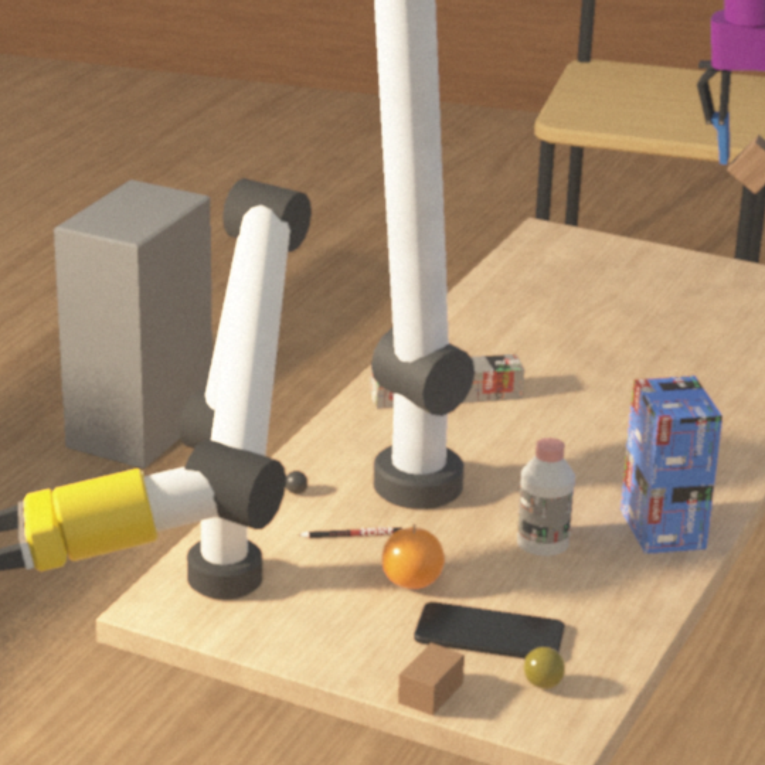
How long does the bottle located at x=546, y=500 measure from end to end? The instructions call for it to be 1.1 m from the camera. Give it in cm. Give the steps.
Distance from the camera ~ 218.4 cm
Edge pixels: (542, 555), (551, 437)
Size in the image = sqrt((551 - 542)**2 + (555 - 437)**2) = 118 px
Focal length ~ 2090 px
Real size = distance from the camera * size in the image / focal length = 218.4 * 118 / 2090 = 12.3 cm
